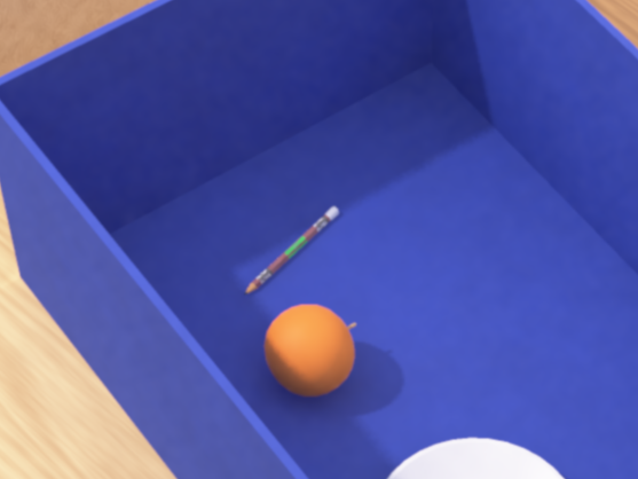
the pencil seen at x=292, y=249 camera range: 1.7 m
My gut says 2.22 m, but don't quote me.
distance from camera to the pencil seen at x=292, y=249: 1.7 m
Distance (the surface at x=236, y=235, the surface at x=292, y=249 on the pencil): 0.05 m
